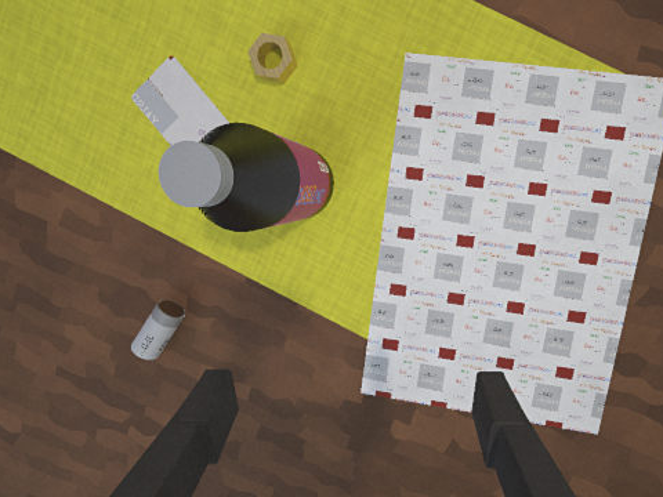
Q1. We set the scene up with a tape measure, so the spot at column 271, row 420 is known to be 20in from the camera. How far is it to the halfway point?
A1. 10in

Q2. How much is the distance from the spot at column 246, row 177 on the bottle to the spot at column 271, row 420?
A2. Approx. 13.7in

